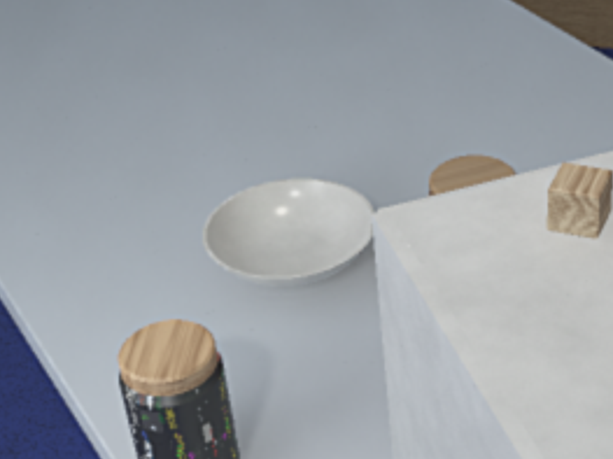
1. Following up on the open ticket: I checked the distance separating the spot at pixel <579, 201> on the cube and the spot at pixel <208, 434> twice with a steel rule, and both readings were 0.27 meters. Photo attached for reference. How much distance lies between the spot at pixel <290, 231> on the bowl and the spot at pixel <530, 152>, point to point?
Around 0.216 meters
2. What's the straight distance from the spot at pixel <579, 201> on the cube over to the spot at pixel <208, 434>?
0.27 meters
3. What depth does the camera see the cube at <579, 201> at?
Around 0.635 meters
